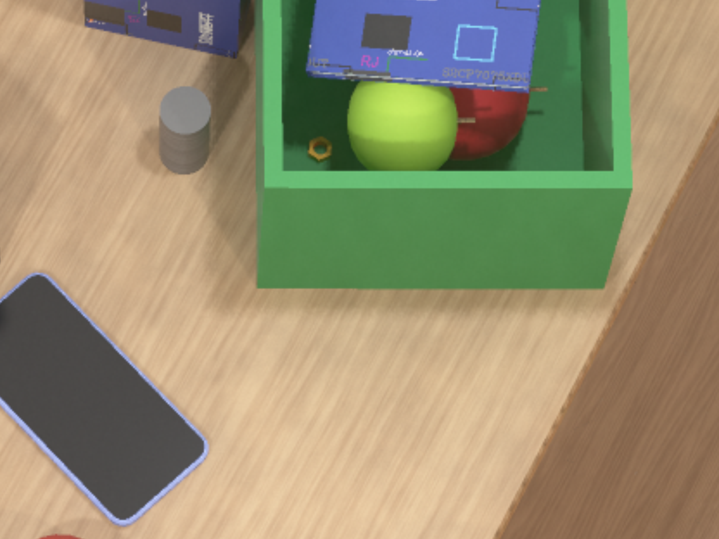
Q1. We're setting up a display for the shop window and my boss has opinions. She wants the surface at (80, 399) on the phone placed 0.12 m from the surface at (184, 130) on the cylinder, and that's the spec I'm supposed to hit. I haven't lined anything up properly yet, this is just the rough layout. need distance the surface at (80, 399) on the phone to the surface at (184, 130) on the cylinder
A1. Around 0.16 m

